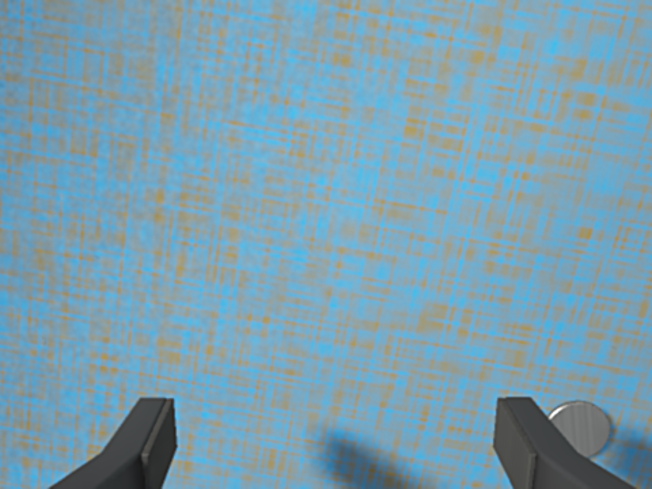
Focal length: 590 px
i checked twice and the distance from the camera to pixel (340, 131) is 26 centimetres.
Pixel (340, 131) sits 26 centimetres from the camera.
